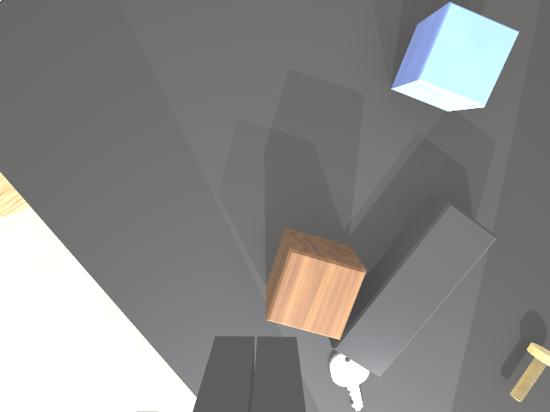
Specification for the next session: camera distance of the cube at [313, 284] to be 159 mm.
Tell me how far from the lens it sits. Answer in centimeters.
18.5cm.
